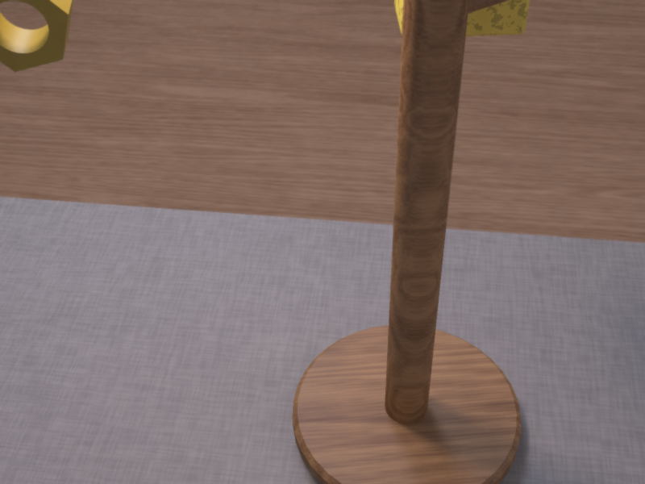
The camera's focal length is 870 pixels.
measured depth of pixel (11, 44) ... 31 centimetres.
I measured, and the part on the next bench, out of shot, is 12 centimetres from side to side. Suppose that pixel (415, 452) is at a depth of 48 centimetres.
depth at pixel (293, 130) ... 210 centimetres.
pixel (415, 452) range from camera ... 48 centimetres.
